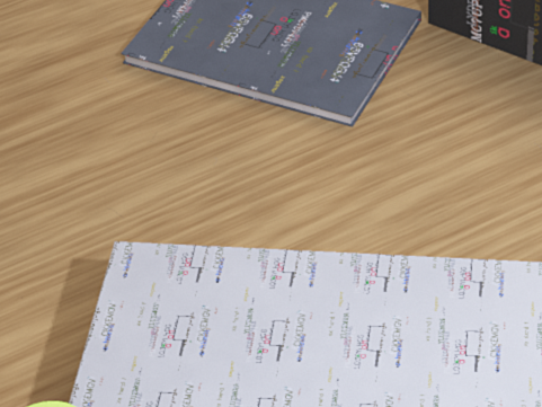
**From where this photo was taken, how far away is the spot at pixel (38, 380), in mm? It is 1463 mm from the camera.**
1463 mm

